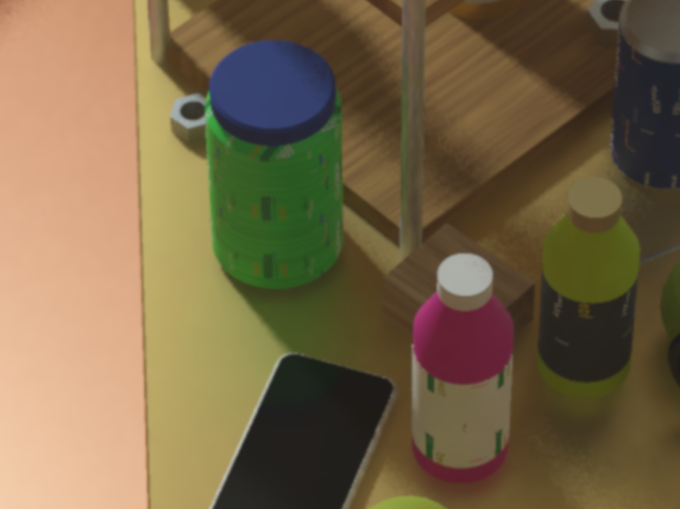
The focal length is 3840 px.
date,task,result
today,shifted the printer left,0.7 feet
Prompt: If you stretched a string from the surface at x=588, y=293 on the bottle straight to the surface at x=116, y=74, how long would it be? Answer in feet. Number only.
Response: 3.8

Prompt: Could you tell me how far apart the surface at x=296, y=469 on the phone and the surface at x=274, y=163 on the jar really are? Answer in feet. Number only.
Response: 0.6

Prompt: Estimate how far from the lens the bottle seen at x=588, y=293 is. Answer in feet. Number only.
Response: 7.1

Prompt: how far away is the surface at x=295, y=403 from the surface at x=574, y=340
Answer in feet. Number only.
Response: 0.5

